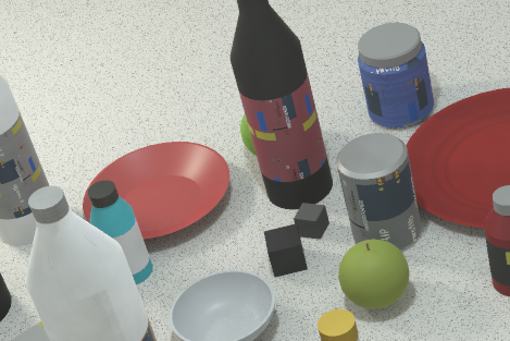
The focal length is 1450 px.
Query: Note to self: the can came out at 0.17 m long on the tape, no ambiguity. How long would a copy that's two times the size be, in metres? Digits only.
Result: 0.34
